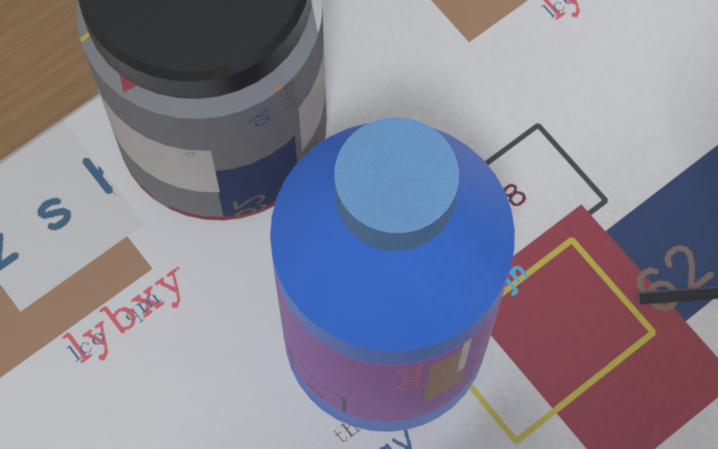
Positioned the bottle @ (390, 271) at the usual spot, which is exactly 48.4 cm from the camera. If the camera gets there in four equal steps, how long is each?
12.1 cm.
